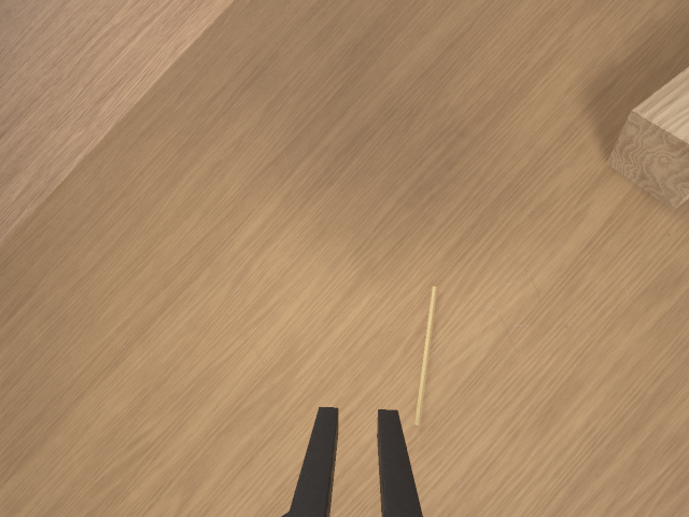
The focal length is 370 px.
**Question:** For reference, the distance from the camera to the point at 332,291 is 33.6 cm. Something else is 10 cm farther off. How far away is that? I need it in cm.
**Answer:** Going by the figure you gave, it's 43.6 cm.

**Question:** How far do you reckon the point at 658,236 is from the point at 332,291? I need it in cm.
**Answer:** Straight line: 24.7 cm.

